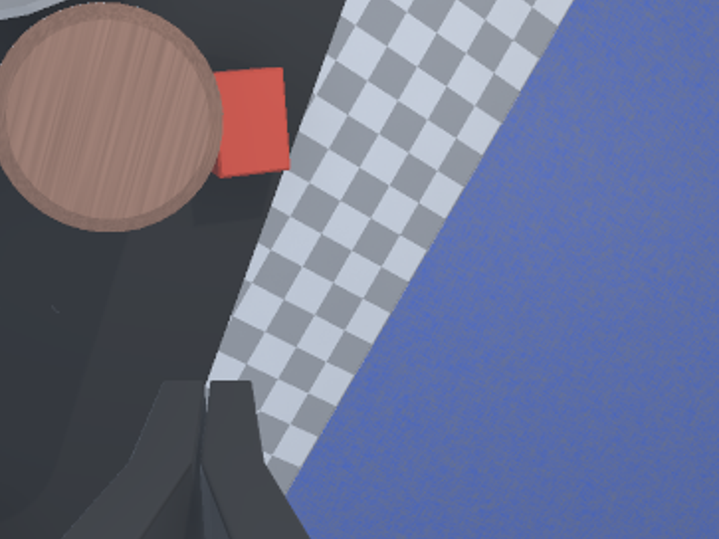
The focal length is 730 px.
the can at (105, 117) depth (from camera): 15.7 cm
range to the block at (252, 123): 27.7 cm
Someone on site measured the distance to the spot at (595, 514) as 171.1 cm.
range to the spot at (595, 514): 171.1 cm
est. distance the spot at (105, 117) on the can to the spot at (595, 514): 174.6 cm
